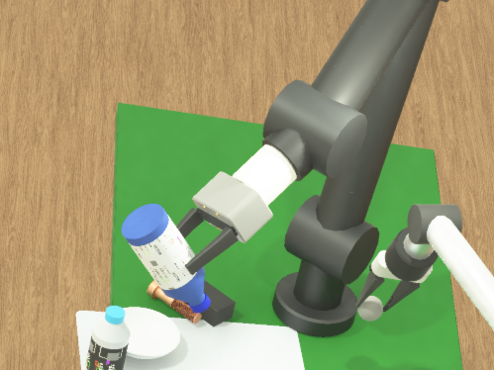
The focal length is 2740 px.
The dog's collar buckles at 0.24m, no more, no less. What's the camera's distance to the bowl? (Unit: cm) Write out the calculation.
True span ≈ 7.8 cm
Edges: (131, 332), (179, 332)
Span in pixels = 179 - 131 = 48 px
Distance = focal length × true span / span in pixels = 2740 × 7.8 / 48 = 445.2 cm
